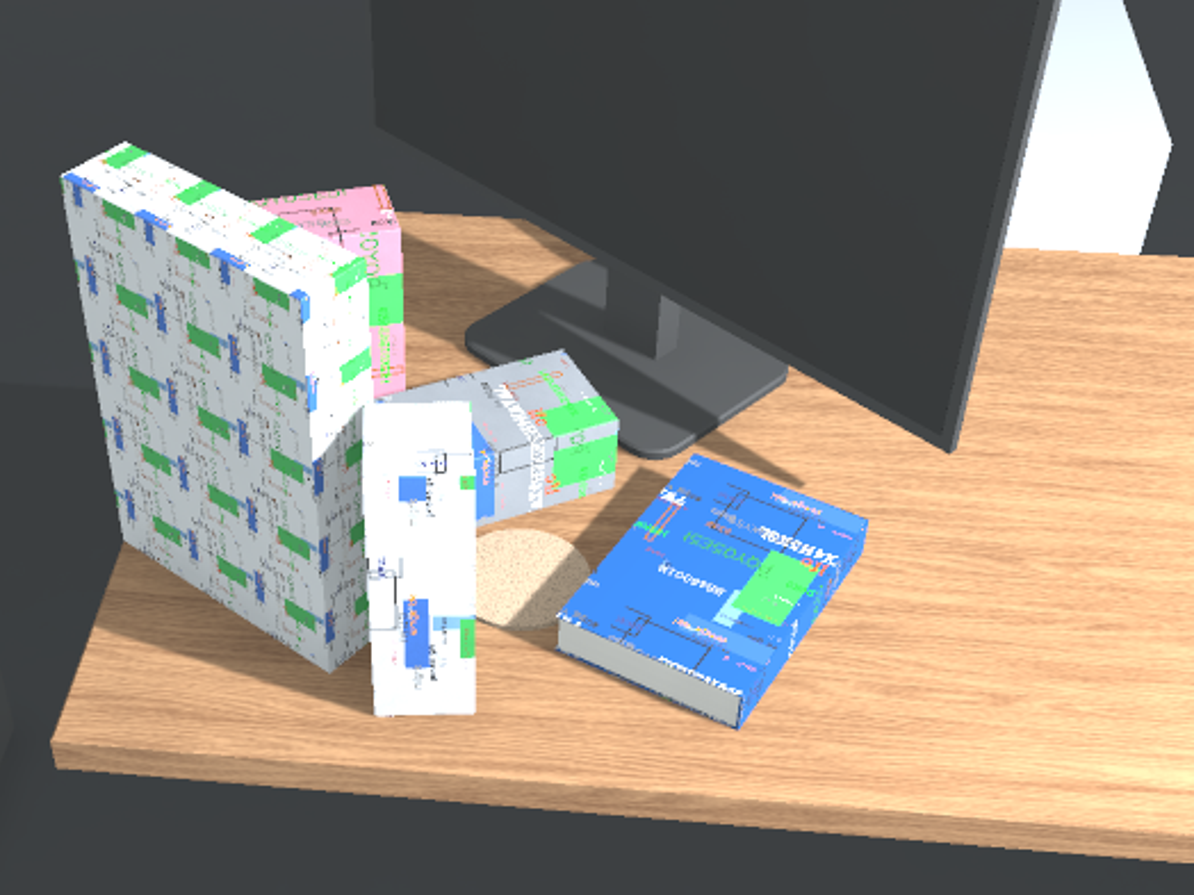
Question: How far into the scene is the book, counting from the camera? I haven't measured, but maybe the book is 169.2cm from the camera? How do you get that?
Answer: Actual span ≈ 14.1 cm
Endpoints: (631, 528), (796, 643)
Span in pixels = √((796 − 631)² + (643 − 528)²) = 201 px
Focal length ≈ 1820 px
Distance = focal length × actual span ÷ span in pixels = 1820 × 14.1 ÷ 201 = 127.7 cm
